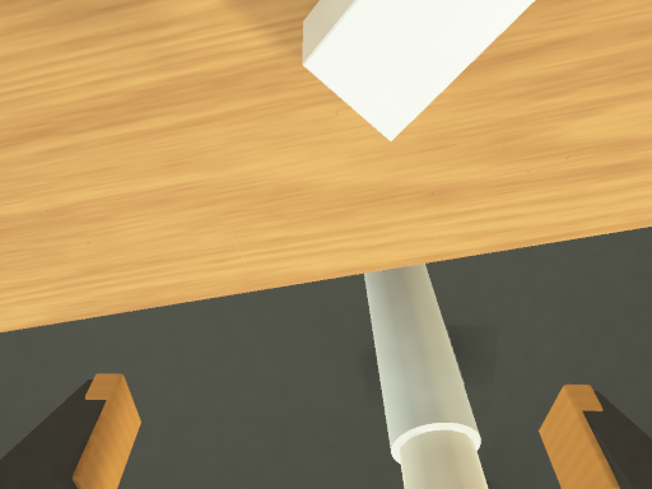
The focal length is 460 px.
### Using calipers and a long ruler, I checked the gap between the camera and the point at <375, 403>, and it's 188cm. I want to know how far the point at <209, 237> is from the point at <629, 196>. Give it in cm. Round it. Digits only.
28

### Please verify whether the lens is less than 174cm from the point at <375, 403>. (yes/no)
no

